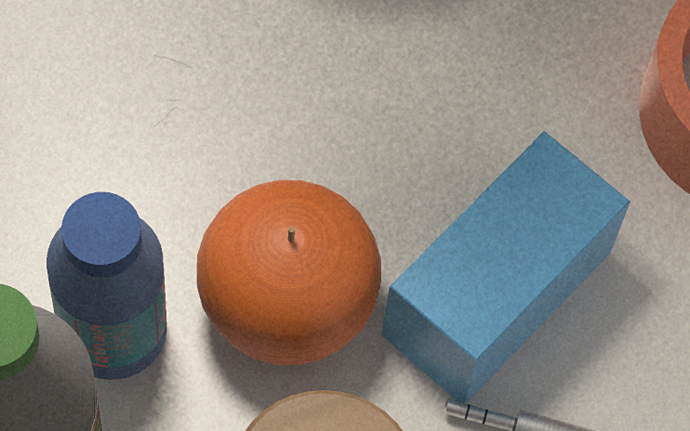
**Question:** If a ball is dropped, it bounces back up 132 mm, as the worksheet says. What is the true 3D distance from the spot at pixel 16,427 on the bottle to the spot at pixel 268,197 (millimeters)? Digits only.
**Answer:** 178

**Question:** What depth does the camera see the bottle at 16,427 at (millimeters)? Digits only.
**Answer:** 838

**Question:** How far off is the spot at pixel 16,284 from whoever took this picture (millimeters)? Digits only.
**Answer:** 1022

